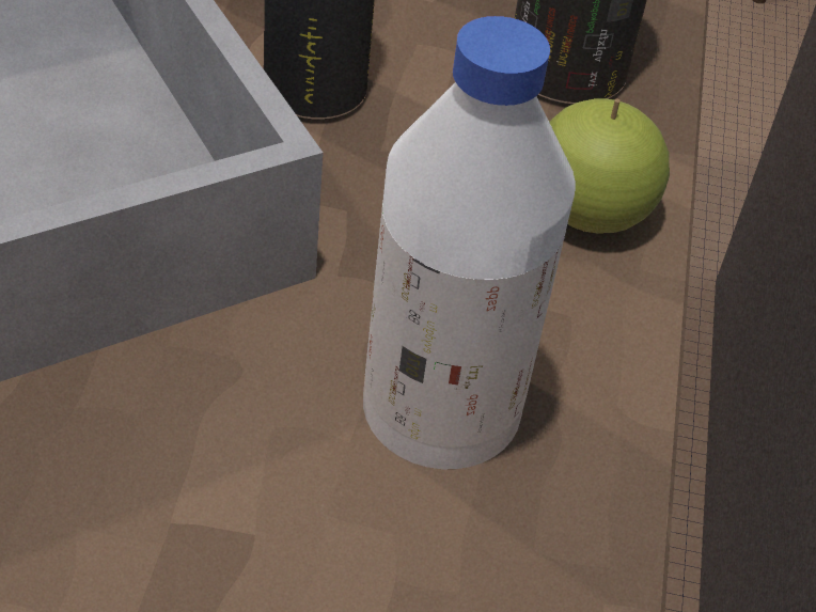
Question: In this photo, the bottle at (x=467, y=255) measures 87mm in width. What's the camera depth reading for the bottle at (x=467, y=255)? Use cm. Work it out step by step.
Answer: Real size = 8.7 cm, as given
Edges: (381, 222), (558, 263)
Apparent size = sqrt((558 - 381)^2 + (263 - 222)^2) = 182 px
Focal length: about 1320 px
Distance = focal length * real size / apparent size = 1320 * 8.7 / 182 = 63.1 cm
